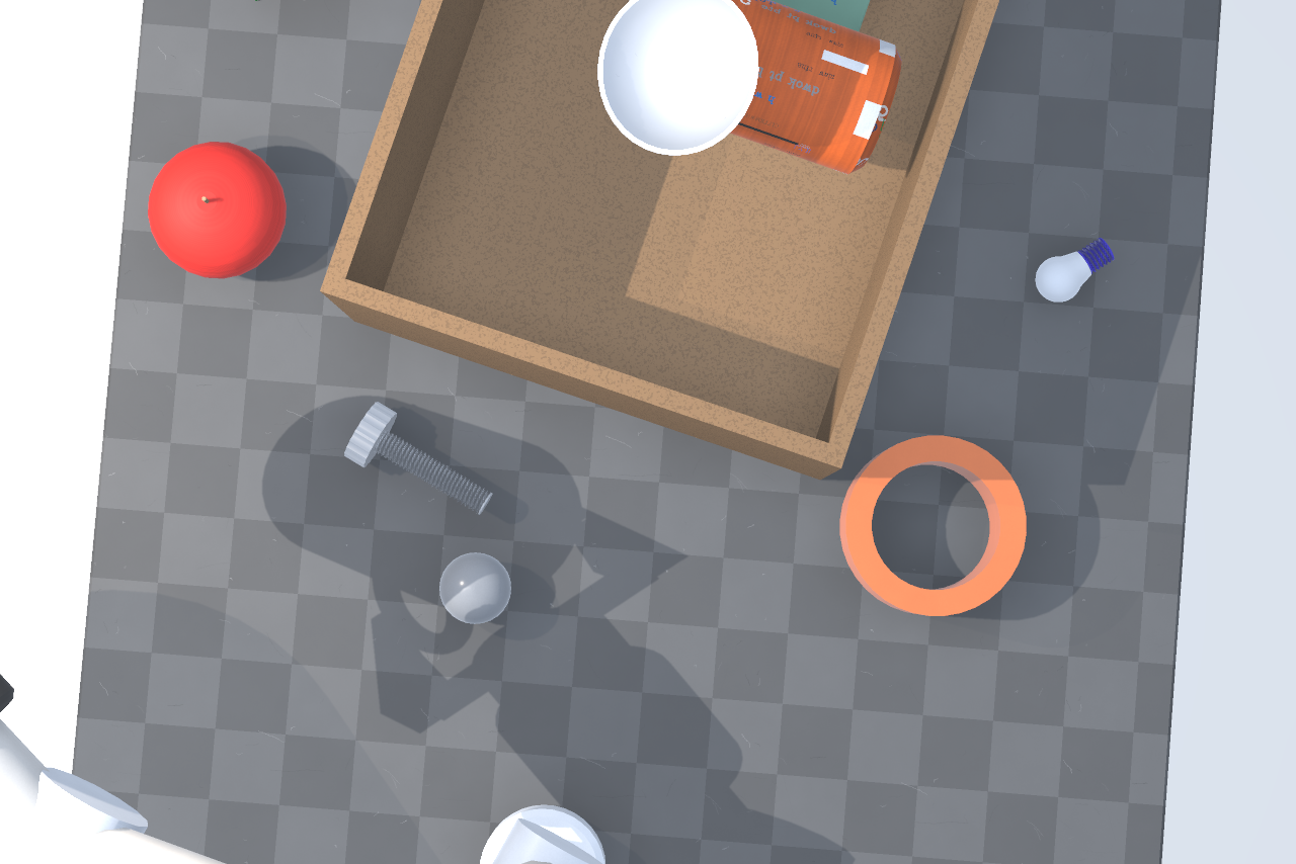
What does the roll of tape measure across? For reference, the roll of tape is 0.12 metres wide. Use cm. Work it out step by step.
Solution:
Physical size = 12.0 cm (as stated)
No estimate is needed, so the answer is 12.0 cm.
